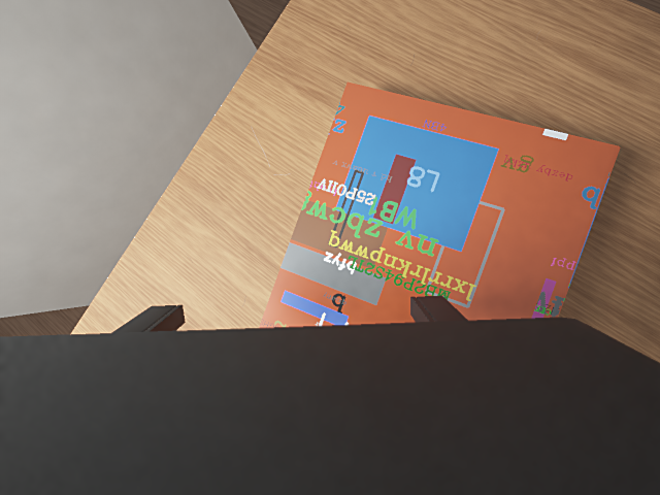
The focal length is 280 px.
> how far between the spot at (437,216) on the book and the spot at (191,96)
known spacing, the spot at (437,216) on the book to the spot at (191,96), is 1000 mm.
Based on your figure, 1000 mm.
